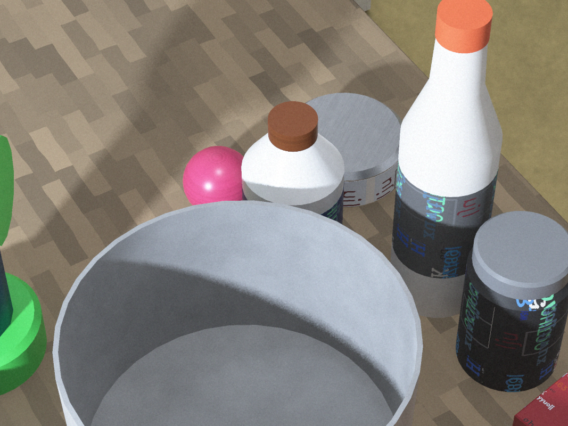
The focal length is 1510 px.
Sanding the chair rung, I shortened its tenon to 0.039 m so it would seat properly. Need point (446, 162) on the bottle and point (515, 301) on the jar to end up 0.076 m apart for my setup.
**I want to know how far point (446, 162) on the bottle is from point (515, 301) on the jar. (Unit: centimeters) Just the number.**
8.8

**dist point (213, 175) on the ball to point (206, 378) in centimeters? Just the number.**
14.1

